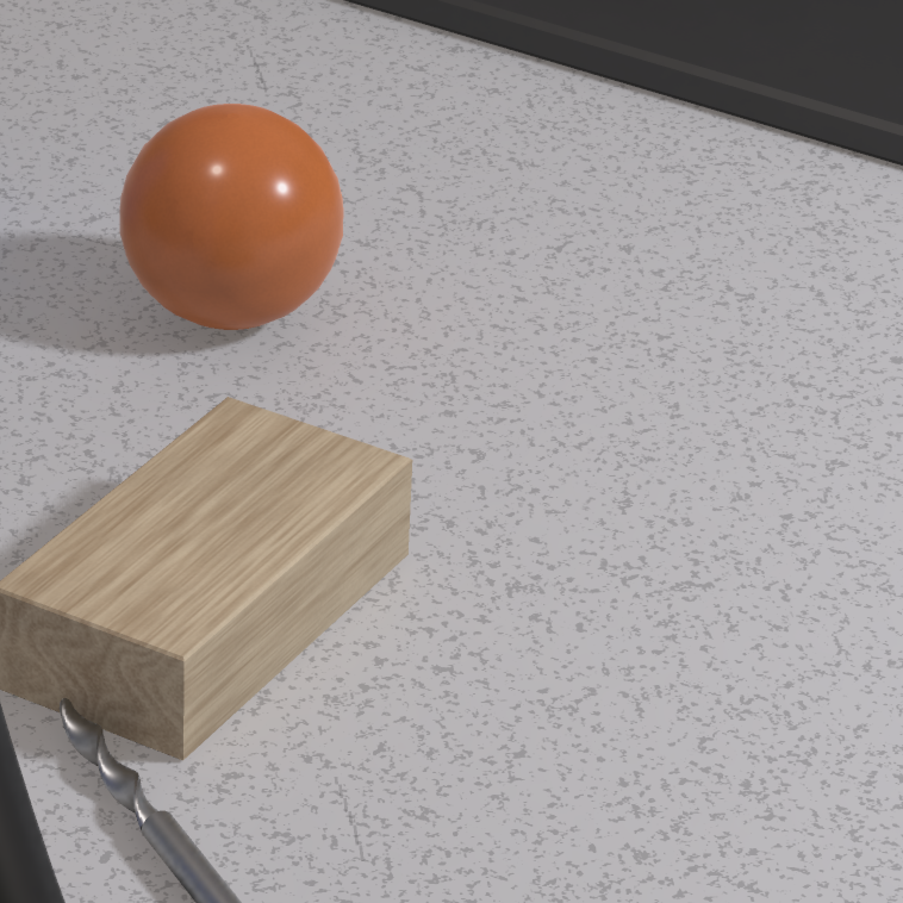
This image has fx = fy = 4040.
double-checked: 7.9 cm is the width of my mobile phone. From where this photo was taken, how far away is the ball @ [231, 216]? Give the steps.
Physical span: about 5.5 cm
Edge pixels: (120, 216), (342, 216)
Span in pixels = 342 - 120 = 222 px
Distance = focal length * physical span / span in pixels = 4040 * 5.5 / 222 = 100.1 cm
